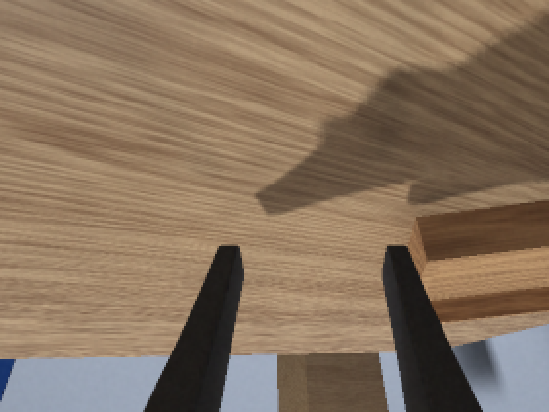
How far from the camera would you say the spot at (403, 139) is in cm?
8.7 centimetres
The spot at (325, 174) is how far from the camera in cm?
10.1 centimetres
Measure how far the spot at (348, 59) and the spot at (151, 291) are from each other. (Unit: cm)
16.3 centimetres
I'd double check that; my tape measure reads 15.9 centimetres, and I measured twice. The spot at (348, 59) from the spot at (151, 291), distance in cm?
15.9 centimetres
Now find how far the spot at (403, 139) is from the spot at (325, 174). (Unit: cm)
2.4 centimetres
